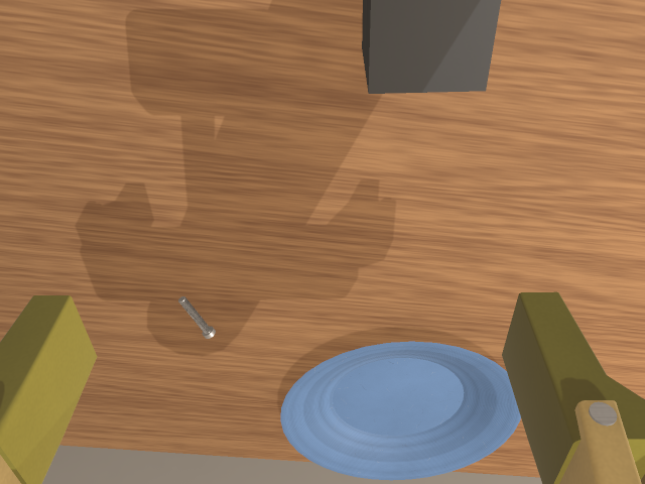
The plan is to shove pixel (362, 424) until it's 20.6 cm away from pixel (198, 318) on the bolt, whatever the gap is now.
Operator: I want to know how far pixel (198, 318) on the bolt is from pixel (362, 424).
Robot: 15.8 cm.
